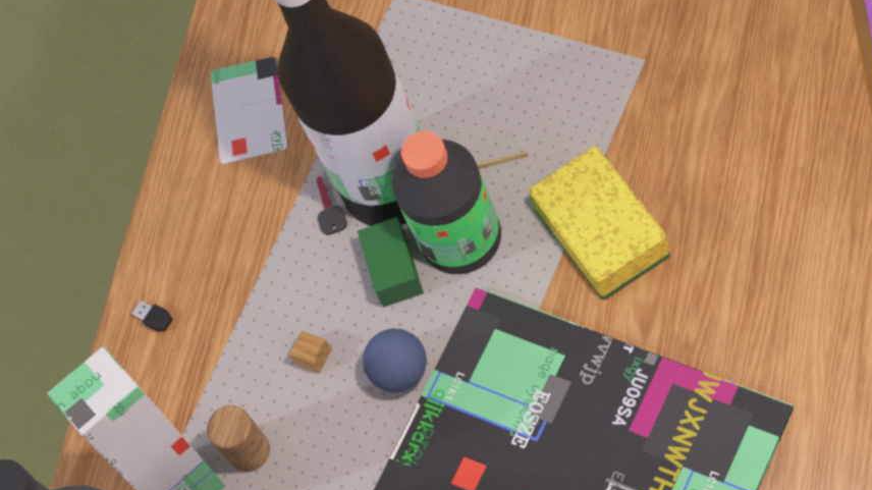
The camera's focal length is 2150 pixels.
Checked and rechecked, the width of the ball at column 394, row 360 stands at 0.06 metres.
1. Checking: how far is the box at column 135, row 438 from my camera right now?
1.89 metres.
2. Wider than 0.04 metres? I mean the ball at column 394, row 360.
Yes.
